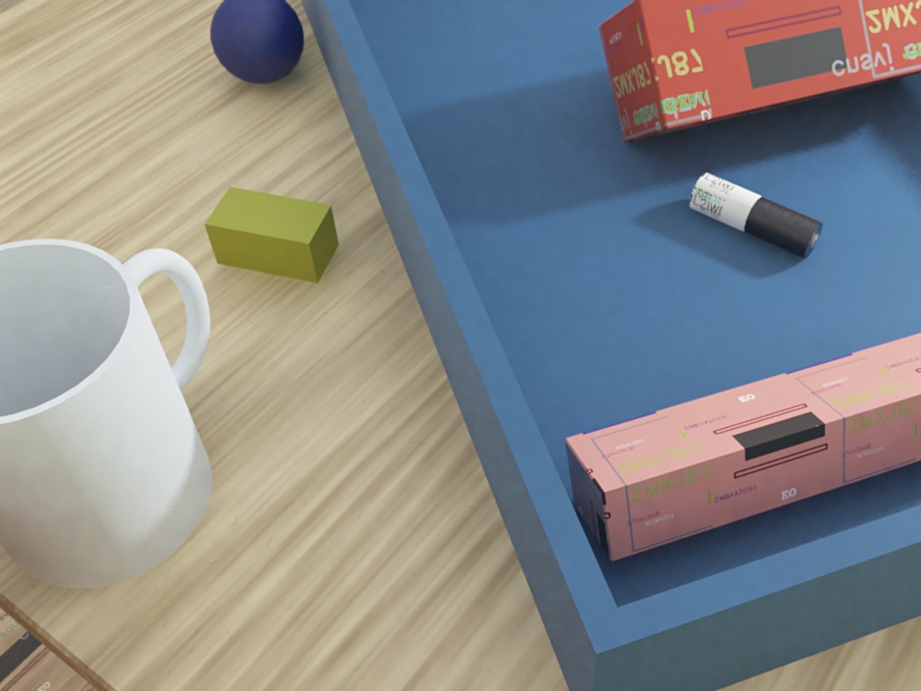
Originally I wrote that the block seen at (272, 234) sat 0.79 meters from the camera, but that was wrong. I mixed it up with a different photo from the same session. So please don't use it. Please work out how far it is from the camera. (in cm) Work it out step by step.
Physical size ≈ 4.2 cm
Edges: (264, 273), (279, 195)
Size in the image = √((279 − 264)² + (273 − 195)²) = 79 px
Focal length ≈ 1040 px
Depth = focal length × physical size / size in the image = 1040 × 4.2 / 79 = 55.3 cm
